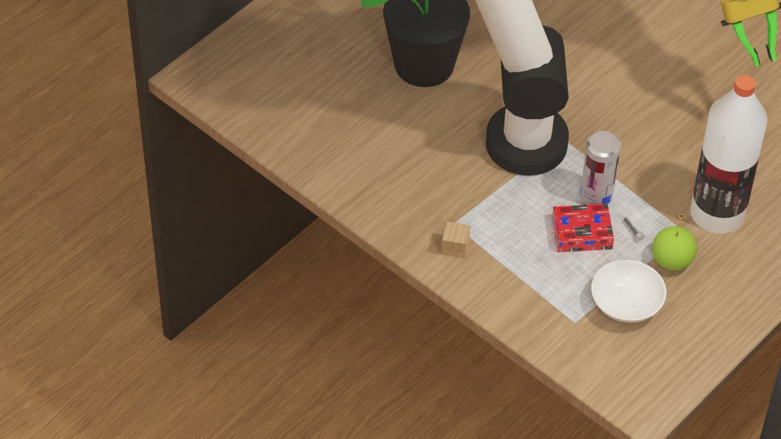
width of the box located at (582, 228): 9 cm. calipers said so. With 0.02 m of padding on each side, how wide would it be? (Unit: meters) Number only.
0.13
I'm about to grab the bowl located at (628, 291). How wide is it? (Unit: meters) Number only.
0.11
